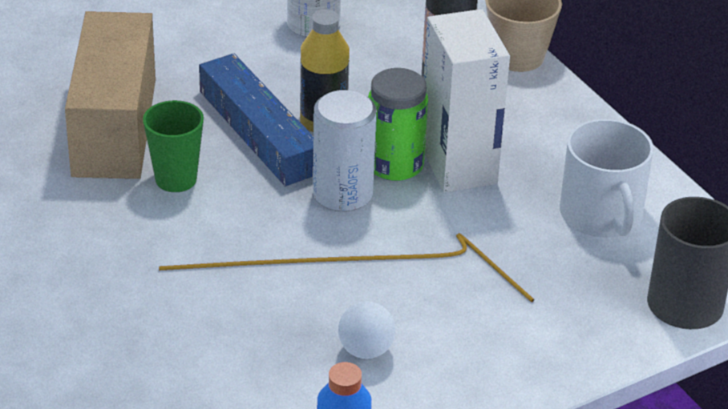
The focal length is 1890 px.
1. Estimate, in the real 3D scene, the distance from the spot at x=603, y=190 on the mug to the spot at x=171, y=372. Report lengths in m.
About 0.5 m
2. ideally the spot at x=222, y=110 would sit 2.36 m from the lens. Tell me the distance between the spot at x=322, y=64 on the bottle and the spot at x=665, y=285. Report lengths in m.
About 0.46 m
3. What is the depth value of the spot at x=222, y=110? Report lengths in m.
About 2.17 m
